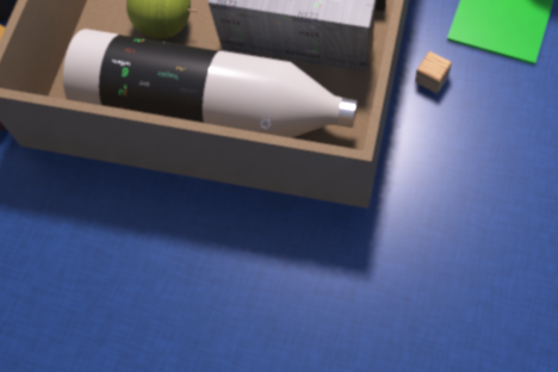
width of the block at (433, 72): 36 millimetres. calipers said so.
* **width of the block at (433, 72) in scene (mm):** 36
